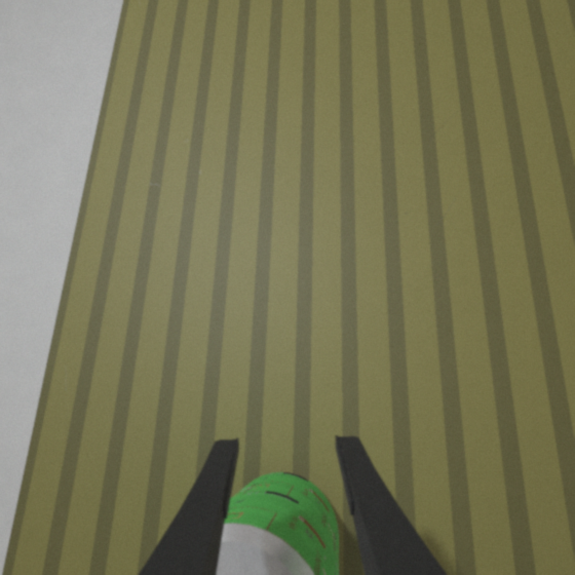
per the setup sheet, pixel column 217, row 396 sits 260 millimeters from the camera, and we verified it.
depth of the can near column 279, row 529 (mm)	135
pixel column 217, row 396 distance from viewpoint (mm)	260
